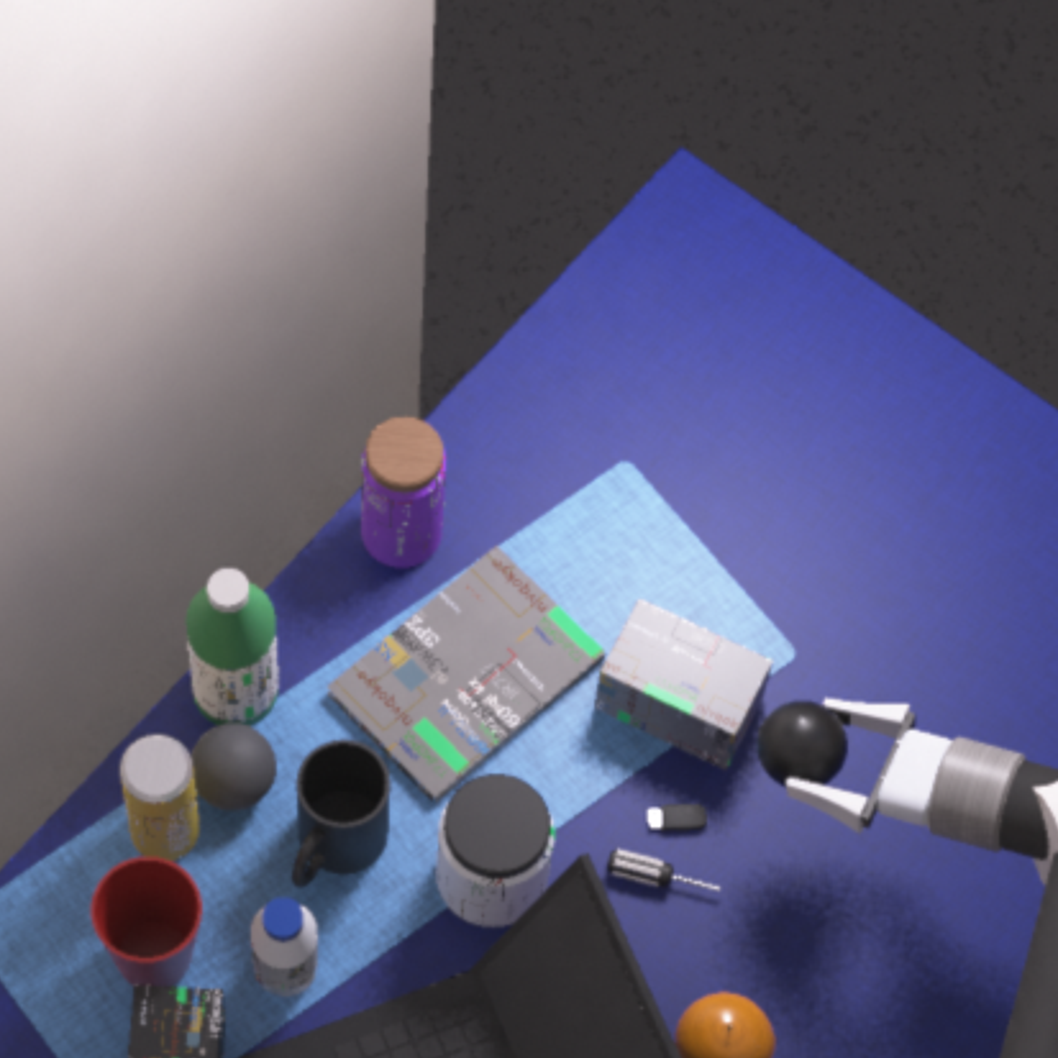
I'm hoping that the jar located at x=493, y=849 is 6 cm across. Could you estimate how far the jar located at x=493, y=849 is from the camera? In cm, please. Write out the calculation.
Real size ≈ 8.3 cm
Edge pixels: (440, 846), (552, 854)
Size in pixels = sqrt((552 - 440)^2 + (854 - 846)^2) = 112 px
Focal length ≈ 3480 px
Depth = focal length * real size / size in pixels = 3480 * 8.3 / 112 = 257.9 cm
